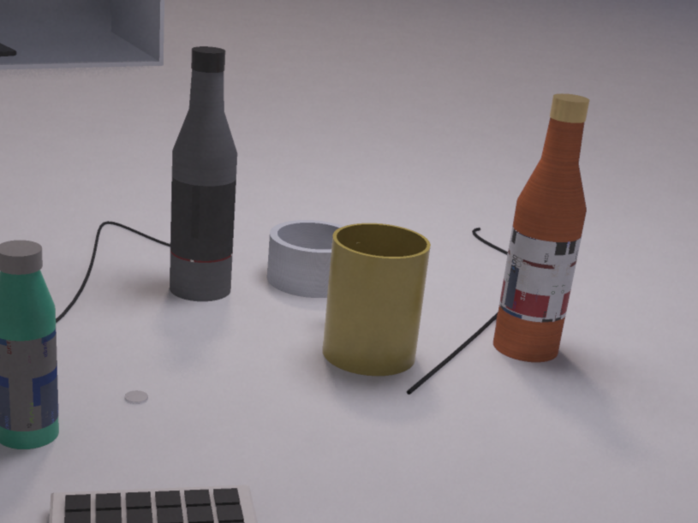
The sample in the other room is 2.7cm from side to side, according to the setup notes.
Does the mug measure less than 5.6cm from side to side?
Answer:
no
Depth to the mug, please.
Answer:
86.1cm
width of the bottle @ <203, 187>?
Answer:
5.8cm
